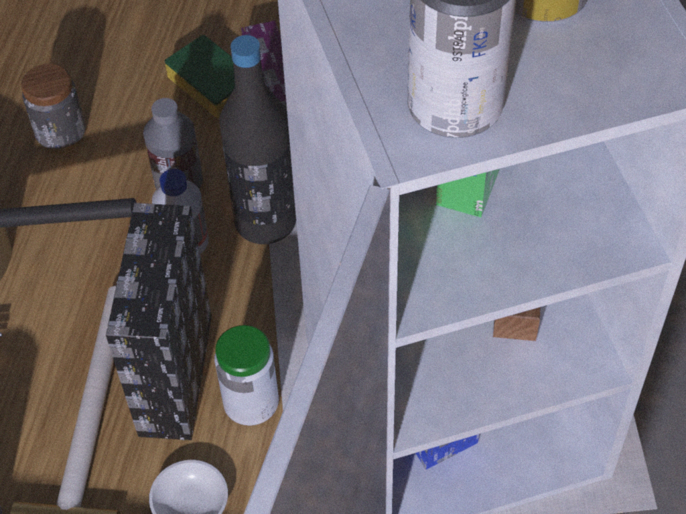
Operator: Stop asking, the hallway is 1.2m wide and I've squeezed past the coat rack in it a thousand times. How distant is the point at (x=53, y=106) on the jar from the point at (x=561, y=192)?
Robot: Roughly 0.75m.
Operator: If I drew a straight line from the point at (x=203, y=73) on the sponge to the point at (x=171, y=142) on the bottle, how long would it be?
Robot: About 0.189m.
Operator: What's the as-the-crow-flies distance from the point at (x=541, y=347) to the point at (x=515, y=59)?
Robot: Straight line: 0.4m.
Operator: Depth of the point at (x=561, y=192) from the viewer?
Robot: Close to 1.115m.
